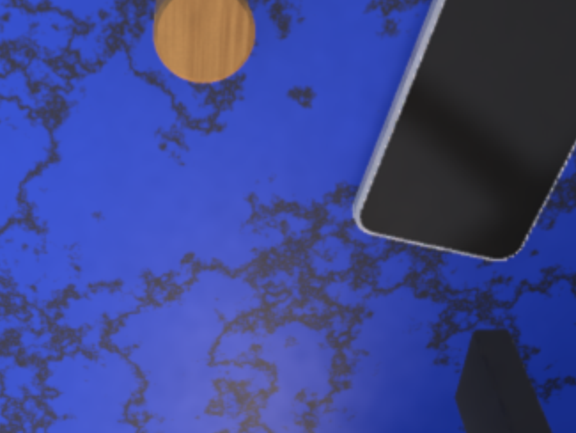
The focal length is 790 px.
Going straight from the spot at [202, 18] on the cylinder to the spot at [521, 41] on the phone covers 13 cm.
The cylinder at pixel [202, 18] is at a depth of 24.5 cm.
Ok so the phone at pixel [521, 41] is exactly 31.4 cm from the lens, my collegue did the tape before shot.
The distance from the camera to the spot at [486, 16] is 30.7 cm.
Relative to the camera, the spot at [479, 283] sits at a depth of 37.8 cm.
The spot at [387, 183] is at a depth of 33.7 cm.
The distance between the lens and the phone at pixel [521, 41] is 31.4 cm.
